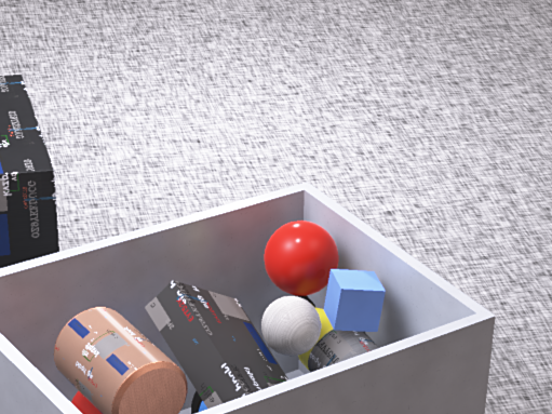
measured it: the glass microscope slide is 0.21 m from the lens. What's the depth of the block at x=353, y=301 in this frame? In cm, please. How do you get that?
True span ≈ 5.5 cm
Edges: (325, 299), (383, 302)
Span in pixels = √((383 − 325)² + (302 − 299)²) = 58 px
Focal length ≈ 1730 px
Distance from the camera = focal length × true span ÷ span in pixels = 1730 × 5.5 ÷ 58 = 164.1 cm
